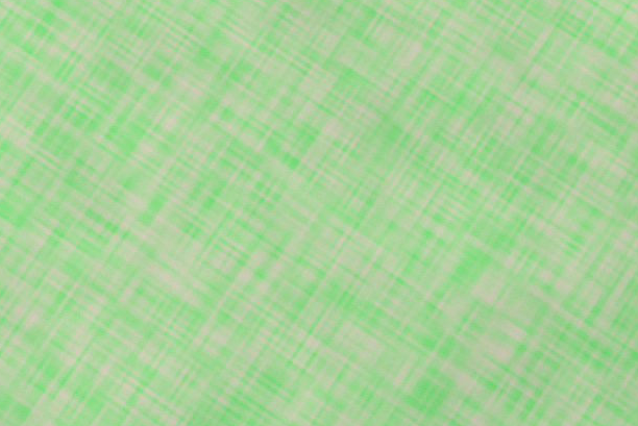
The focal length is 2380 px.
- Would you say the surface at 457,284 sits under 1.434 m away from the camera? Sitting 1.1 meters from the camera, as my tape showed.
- Yes
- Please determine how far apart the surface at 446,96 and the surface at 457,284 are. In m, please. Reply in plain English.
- Straight line: 0.09 m.
